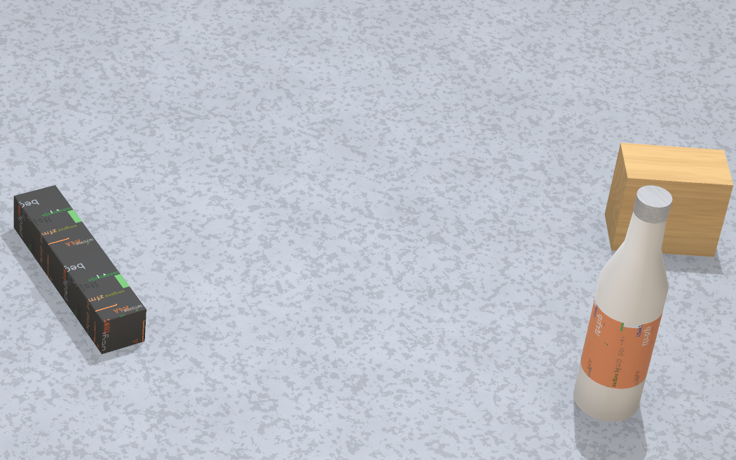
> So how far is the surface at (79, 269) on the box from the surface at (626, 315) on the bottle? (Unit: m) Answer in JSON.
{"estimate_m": 0.49}
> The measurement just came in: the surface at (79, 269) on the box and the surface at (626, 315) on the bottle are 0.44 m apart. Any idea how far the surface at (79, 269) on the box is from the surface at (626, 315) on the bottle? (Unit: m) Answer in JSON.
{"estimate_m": 0.44}
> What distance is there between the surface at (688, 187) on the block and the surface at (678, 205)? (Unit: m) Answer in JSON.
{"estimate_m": 0.02}
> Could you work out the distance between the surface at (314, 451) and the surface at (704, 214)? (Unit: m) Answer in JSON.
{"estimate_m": 0.44}
